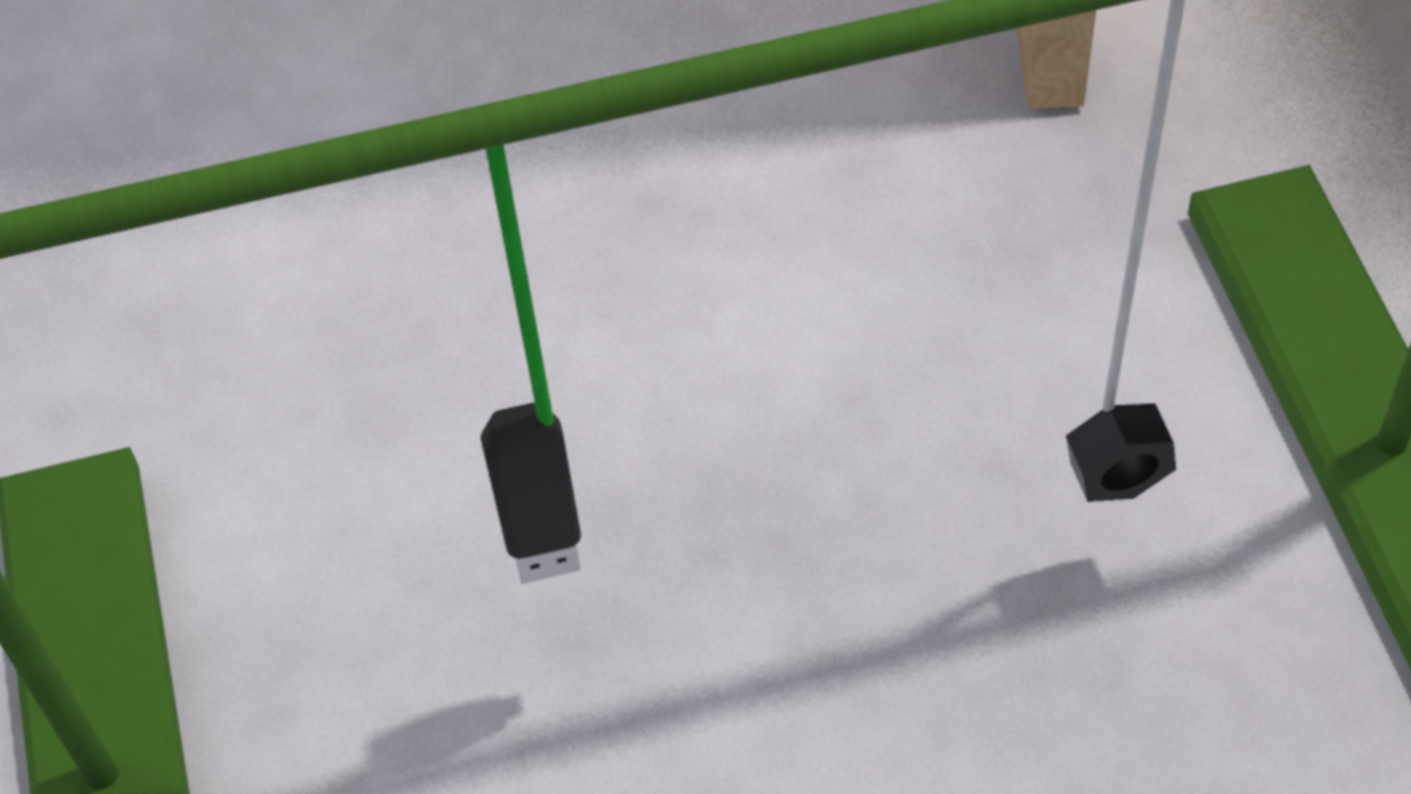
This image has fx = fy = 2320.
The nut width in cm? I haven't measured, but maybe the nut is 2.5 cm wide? roughly 2 cm
